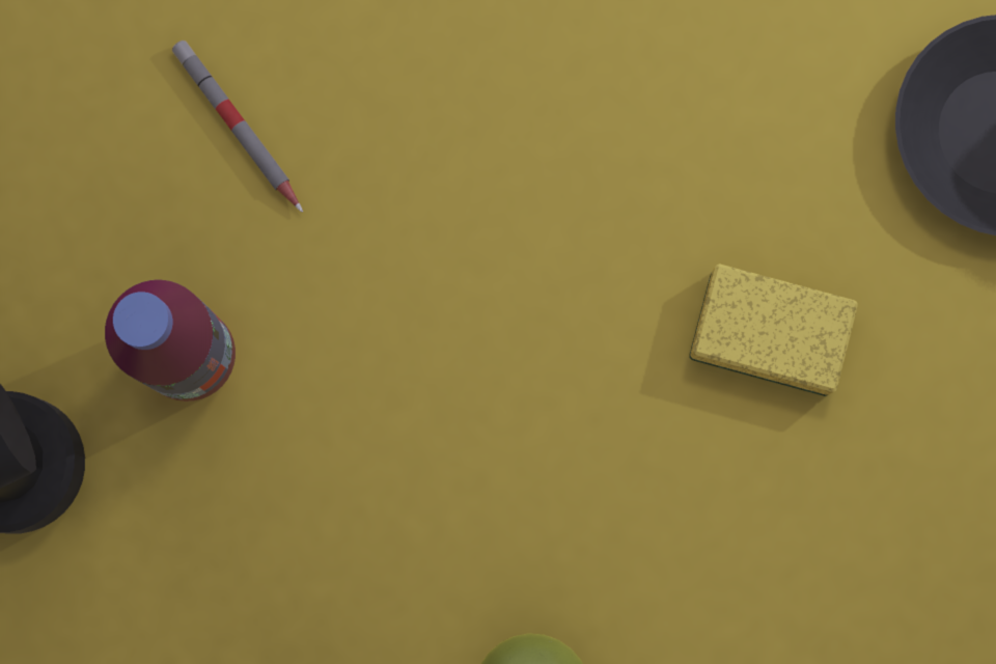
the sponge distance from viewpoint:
1042 millimetres.
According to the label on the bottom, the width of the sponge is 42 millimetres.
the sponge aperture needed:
42 millimetres.
